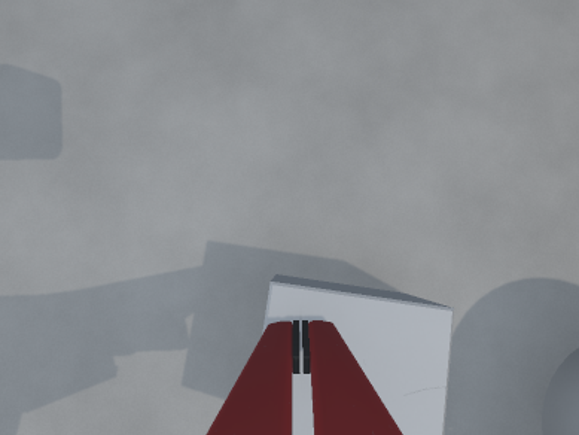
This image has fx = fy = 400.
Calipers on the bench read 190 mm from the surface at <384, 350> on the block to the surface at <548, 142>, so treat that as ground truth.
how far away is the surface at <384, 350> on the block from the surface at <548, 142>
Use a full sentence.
As the crow flies, the surface at <384, 350> on the block to the surface at <548, 142> is 190 mm.

